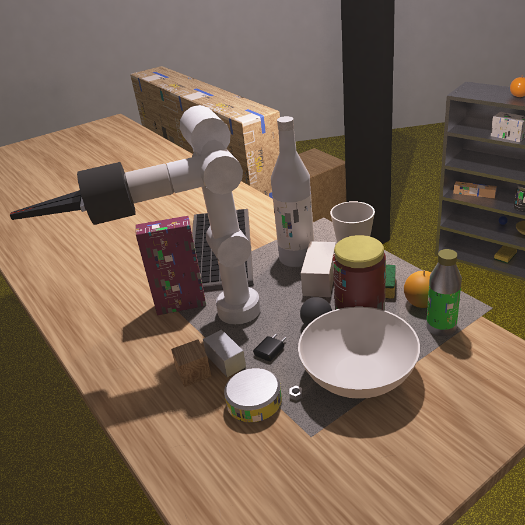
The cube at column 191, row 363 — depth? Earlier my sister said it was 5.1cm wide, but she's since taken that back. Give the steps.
Physical span ≈ 5.0 cm
Endpoints: (176, 368), (206, 357)
Span in the image = sqrt((206 - 176)^2 + (368 - 357)^2) = 32 px
Focal length ≈ 580 px
Distance = focal length * physical span / span in the image = 580 * 5.0 / 32 = 90.6 cm
